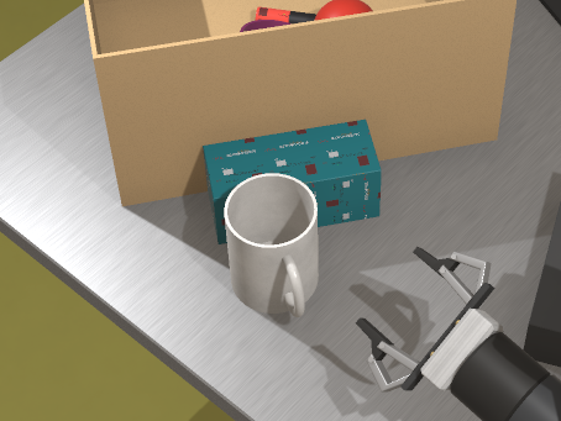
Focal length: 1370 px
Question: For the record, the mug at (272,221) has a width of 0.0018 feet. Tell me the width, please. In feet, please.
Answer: It looks closer to 0.3 feet, so I'd double-check that 0.0018 feet.

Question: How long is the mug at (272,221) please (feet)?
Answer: It comes to about 0.4 feet.

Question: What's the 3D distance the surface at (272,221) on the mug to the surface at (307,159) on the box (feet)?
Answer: Just about 0.2 feet.

